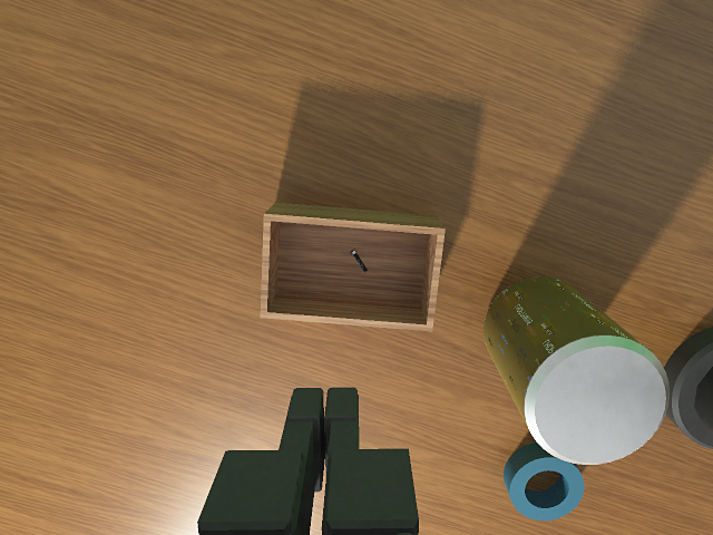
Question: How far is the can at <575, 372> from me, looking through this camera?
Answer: Around 271 millimetres.

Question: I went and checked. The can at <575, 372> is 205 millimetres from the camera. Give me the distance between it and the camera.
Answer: 205 millimetres.

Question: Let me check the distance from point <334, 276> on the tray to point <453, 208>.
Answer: Around 69 millimetres.

